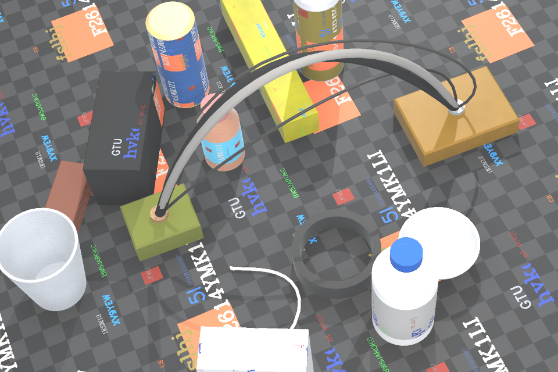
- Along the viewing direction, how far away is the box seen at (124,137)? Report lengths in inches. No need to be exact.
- about 47 inches
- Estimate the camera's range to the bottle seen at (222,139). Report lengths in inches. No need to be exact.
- about 47 inches
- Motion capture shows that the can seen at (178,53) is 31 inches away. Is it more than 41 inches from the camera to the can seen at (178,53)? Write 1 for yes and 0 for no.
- 0
